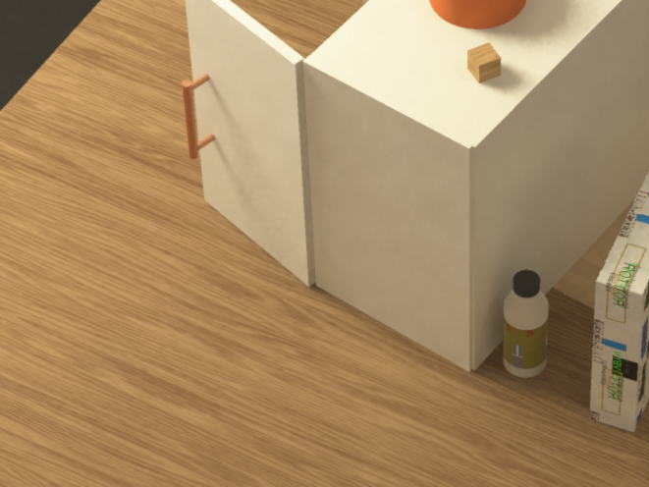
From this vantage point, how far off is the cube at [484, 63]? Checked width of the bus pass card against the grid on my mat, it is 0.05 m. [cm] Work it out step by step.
True size: about 3.6 cm
Edge pixels: (469, 68), (500, 56)
Apparent size = sqrt((500 - 469)^2 + (68 - 56)^2) = 33 px
Focal length: about 3020 px
Depth = focal length * true size / apparent size = 3020 * 3.6 / 33 = 329.5 cm
